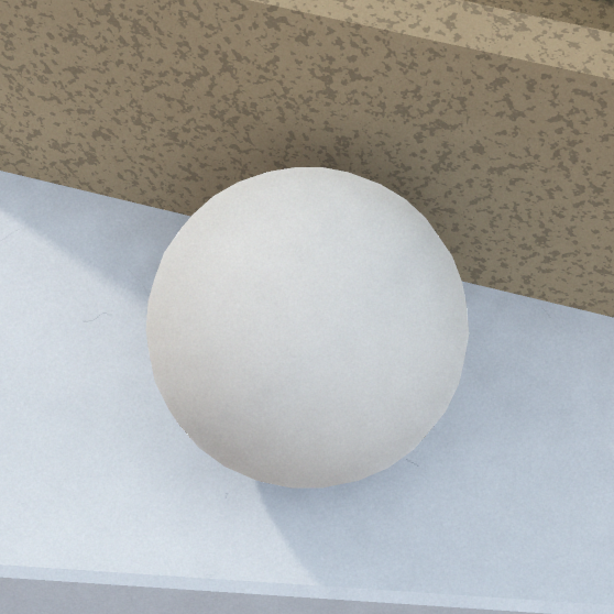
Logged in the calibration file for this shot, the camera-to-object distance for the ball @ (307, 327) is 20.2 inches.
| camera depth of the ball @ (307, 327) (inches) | 20.2 |
